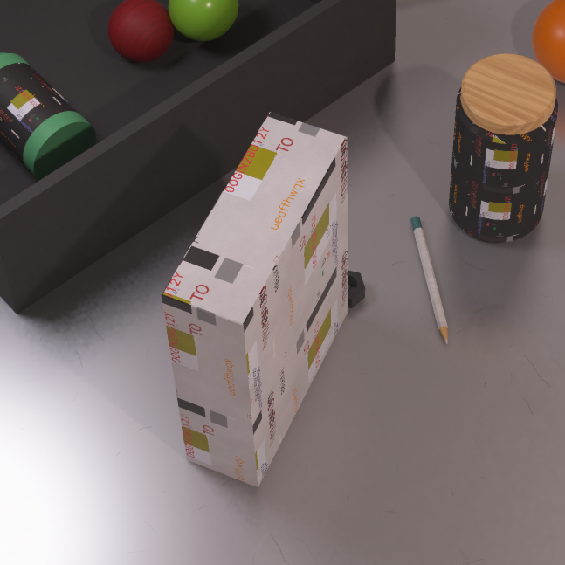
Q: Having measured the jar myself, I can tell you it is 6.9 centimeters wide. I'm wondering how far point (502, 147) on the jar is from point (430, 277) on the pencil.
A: 12.5 centimeters
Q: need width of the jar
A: From what you told me, 6.9 centimeters.
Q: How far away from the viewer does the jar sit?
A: That's 121.1 centimeters.
